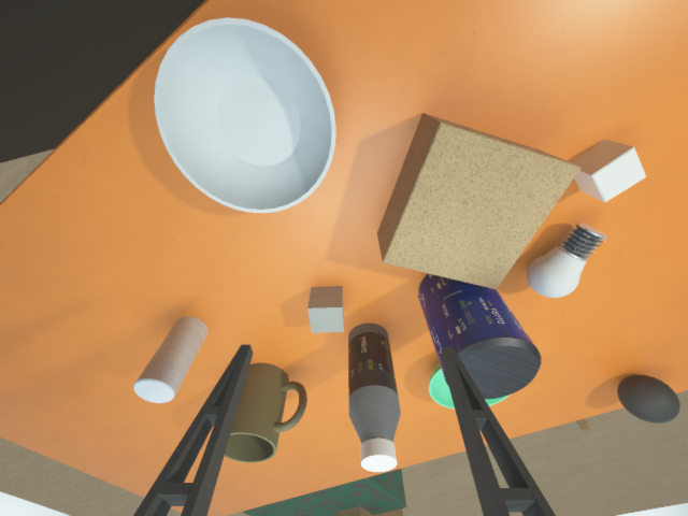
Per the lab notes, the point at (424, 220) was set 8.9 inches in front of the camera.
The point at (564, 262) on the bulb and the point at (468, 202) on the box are 5.2 inches apart.
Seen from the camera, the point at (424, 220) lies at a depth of 8.9 inches.
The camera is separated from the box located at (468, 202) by 8.6 inches.
